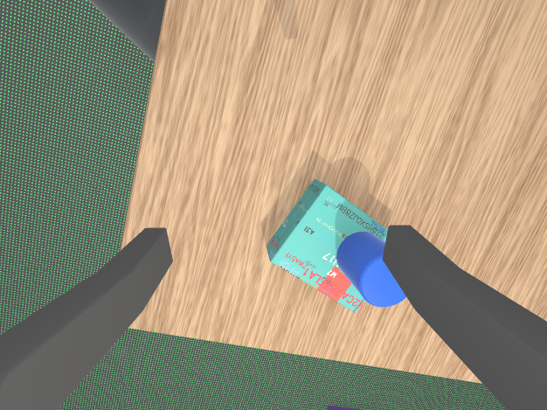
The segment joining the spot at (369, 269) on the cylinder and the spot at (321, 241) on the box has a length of 5.7 cm.
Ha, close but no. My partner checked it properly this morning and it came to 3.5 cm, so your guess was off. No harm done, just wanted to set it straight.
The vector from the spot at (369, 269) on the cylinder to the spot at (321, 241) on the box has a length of 3.5 cm.
